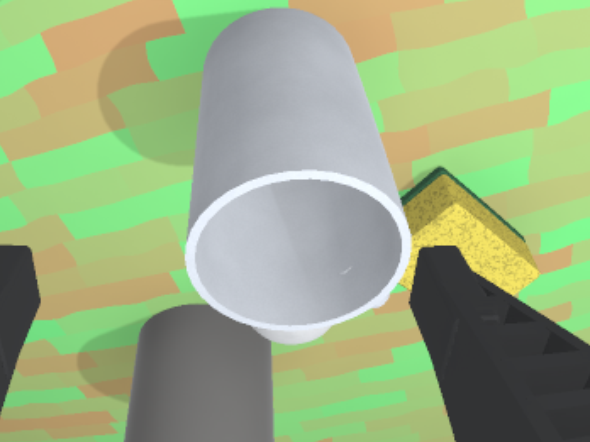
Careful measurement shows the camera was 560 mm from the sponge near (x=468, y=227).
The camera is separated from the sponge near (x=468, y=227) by 560 mm.
